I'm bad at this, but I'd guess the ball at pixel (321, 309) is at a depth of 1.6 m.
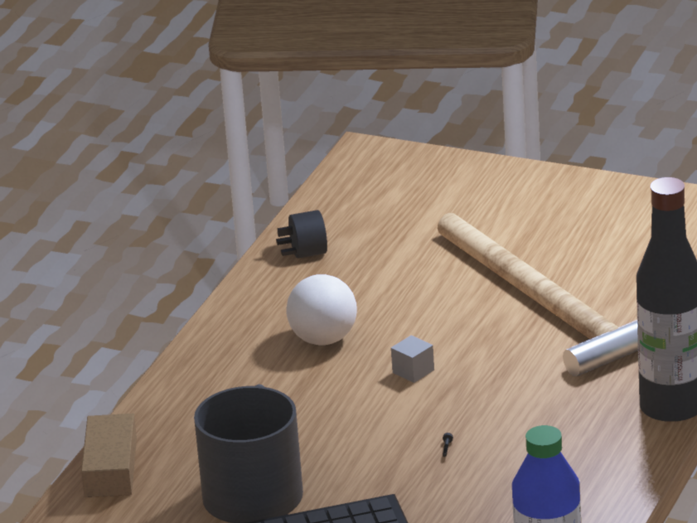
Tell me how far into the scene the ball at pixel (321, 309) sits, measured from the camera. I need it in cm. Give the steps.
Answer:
Physical size ~ 6.6 cm
Opposite edges: (296, 334), (346, 284)
Size in the image = sqrt((346 - 296)**2 + (334 - 284)**2) = 71 px
Focal length ~ 3650 px
Distance = focal length * physical size / size in the image = 3650 * 6.6 / 71 = 339.3 cm
